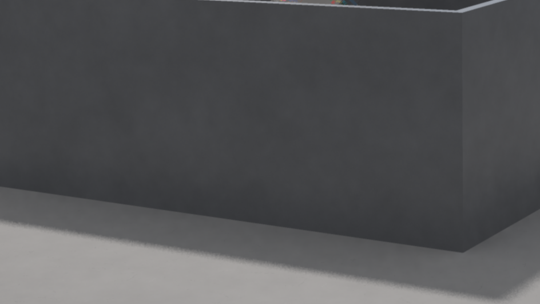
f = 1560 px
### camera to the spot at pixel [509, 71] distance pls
approx. 1.47 meters

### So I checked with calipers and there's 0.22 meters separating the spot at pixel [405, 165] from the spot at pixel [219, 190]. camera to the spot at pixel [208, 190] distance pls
approx. 1.6 meters

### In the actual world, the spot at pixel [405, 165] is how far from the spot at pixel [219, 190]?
0.22 meters

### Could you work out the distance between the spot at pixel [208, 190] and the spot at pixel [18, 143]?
approx. 0.26 meters

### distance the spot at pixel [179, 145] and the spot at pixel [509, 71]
approx. 0.35 meters

